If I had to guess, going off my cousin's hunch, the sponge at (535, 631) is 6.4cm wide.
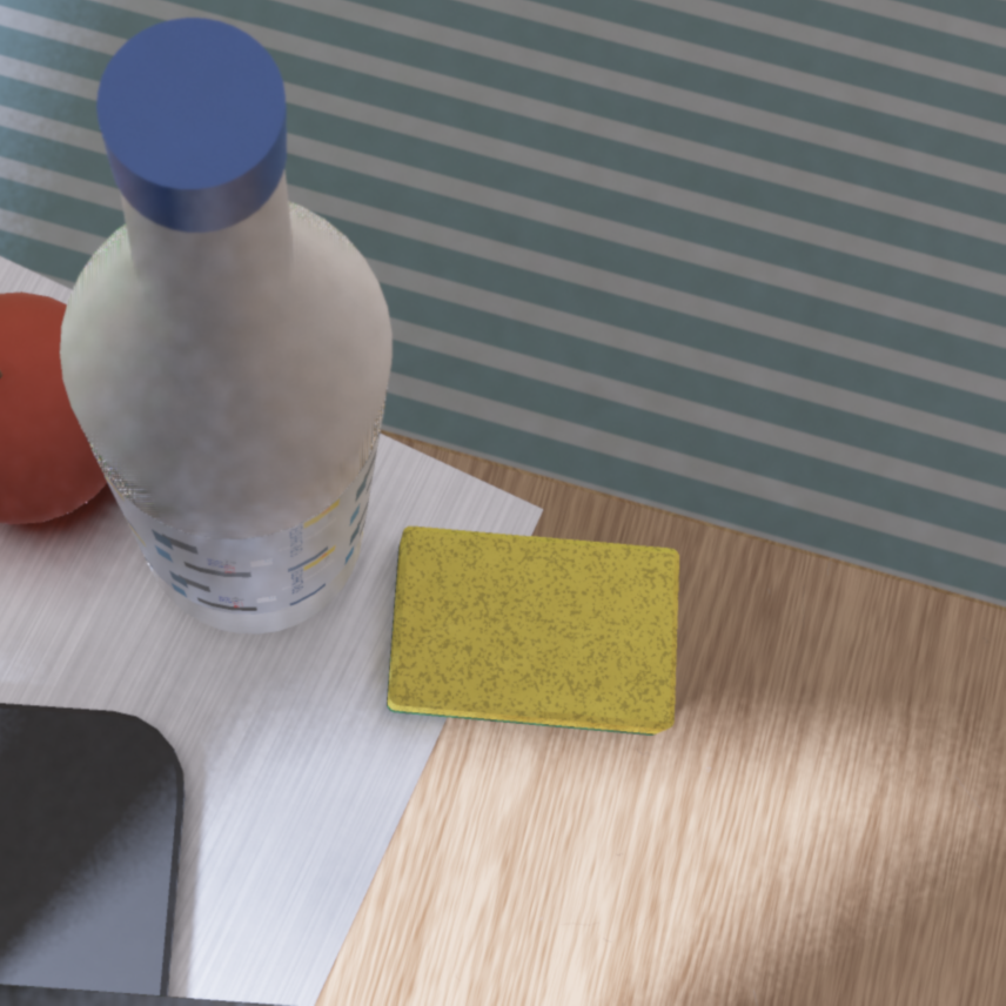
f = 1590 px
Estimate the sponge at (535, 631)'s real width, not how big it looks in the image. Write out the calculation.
Distance from the camera ≈ 50.9 cm
Edge pixels: (528, 725), (544, 537)
Size in pixels = sqrt((544 - 528)^2 + (725 - 537)^2) = 189 px
Real size = distance from the camera * size in pixels / focal length = 50.9 * 189 / 1590 = 6.1 cm
